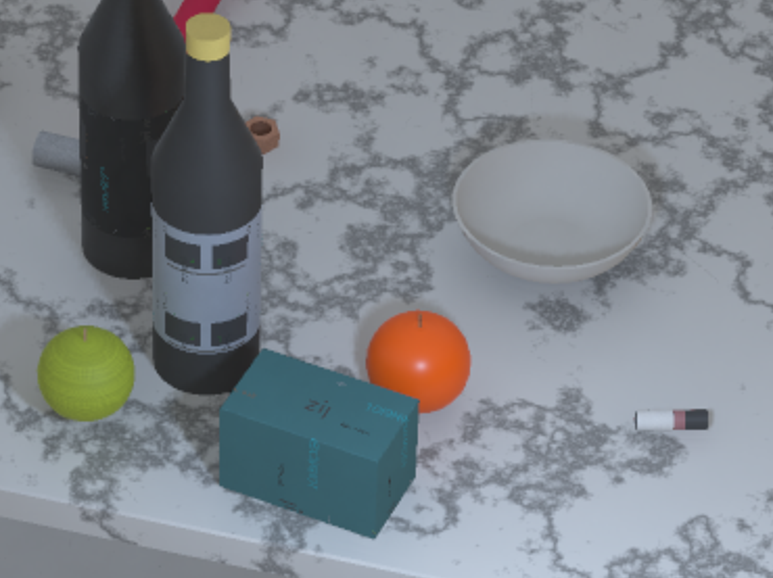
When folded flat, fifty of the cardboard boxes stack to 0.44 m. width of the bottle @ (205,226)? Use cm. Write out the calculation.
Depth ≈ 304.0 cm
Edges: (153, 203), (262, 203)
Apparent size = 262 - 153 = 109 px
Focal length ≈ 4460 px
True size = depth * apparent size / focal length = 304.0 * 109 / 4460 = 7.4 cm
